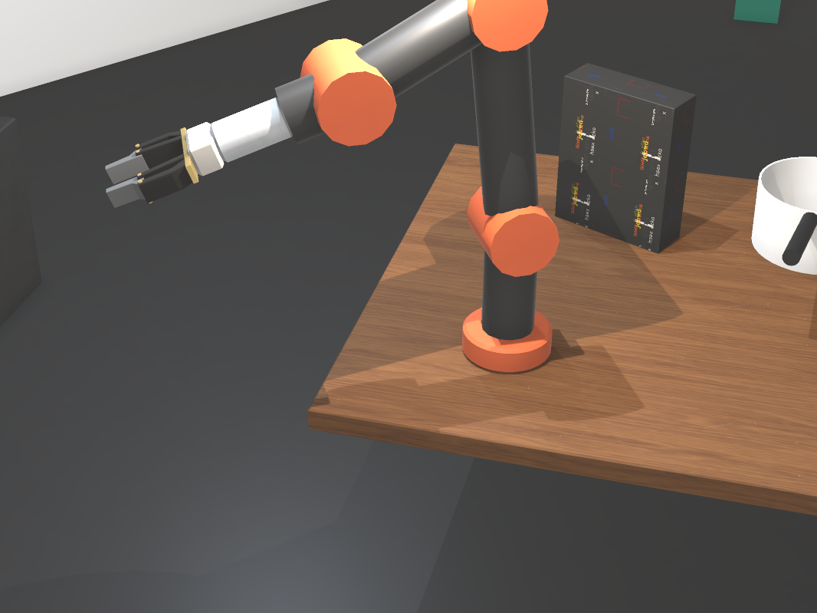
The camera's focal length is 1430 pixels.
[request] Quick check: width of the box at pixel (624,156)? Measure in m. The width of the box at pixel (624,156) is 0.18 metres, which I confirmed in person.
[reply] 0.18
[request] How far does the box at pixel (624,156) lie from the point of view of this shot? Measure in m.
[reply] 1.93
